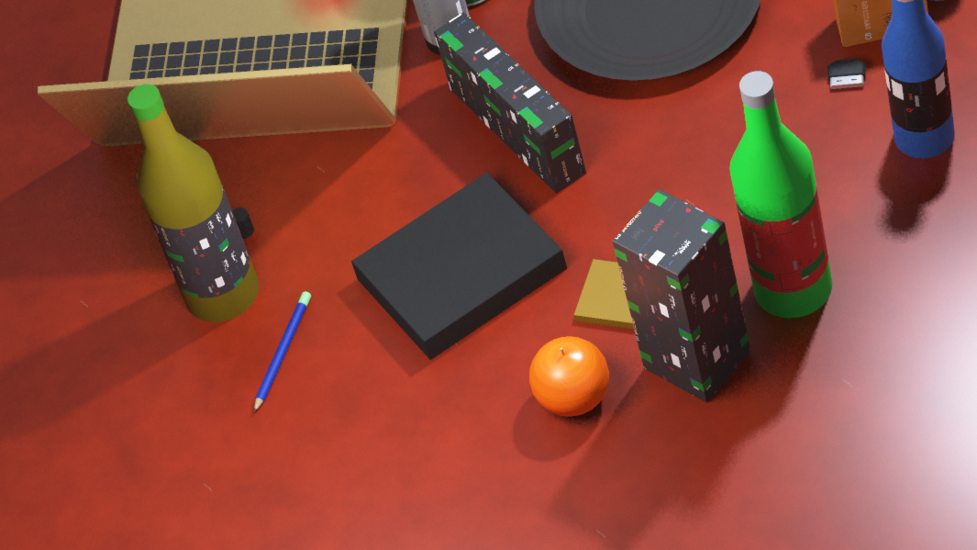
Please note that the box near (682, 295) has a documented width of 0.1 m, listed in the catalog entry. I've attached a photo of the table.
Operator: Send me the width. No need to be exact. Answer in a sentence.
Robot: No need to estimate: it's 0.1 m.
